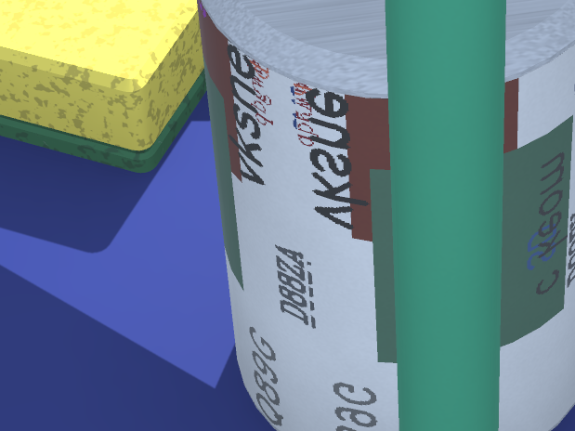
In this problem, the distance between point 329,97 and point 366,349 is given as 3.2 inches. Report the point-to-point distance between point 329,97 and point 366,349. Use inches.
3.2 inches.
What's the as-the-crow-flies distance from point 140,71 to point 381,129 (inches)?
About 6.7 inches.
